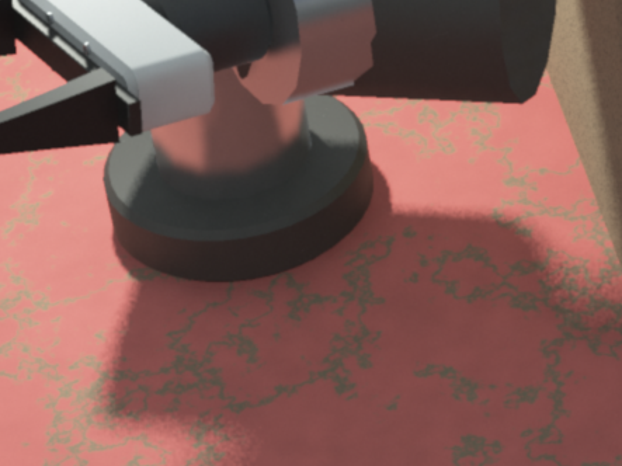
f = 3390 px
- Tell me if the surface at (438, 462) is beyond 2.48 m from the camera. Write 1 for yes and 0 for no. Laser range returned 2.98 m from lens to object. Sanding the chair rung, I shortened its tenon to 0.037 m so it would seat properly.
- 1
